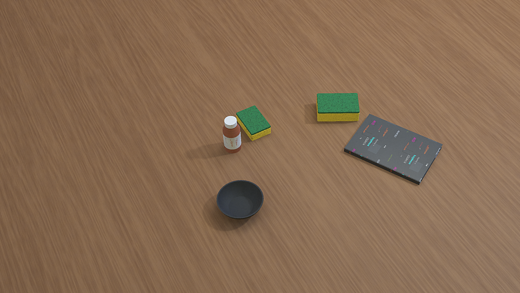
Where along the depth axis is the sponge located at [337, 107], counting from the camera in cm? The depth is 169cm.
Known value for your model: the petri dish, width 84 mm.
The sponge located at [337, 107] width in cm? Close to 7cm.
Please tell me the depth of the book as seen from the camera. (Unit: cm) 163cm, roughly.
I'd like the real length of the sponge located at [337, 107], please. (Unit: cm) 11cm, roughly.
